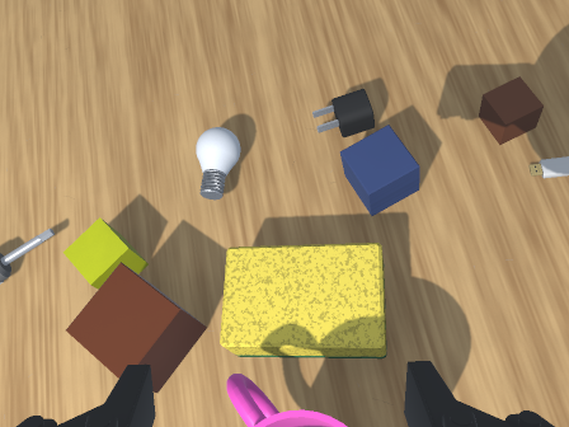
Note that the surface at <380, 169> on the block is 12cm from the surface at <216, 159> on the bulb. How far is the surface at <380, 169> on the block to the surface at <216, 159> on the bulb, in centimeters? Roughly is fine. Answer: No need to estimate: it's 12cm.
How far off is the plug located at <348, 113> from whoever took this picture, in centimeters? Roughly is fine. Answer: It's 43cm away.
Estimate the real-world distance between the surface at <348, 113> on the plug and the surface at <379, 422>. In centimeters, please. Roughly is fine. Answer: Straight line: 21cm.
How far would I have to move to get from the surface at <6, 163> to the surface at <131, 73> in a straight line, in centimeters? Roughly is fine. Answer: Straight line: 13cm.
